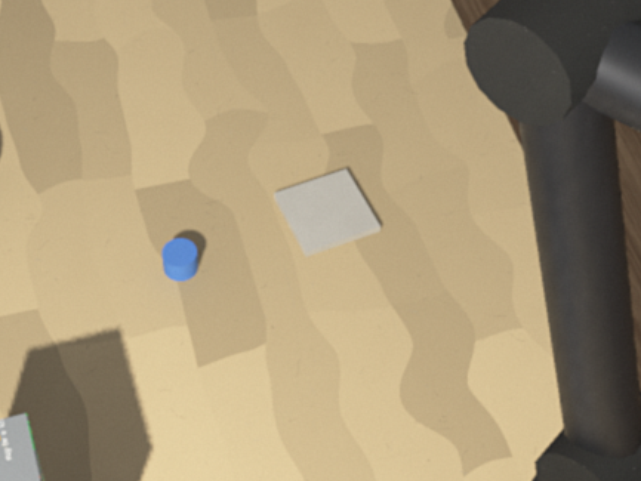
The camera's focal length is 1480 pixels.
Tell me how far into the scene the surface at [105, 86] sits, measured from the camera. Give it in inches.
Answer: about 54.5 inches
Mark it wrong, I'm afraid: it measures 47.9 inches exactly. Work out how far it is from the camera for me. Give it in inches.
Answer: 47.9 inches
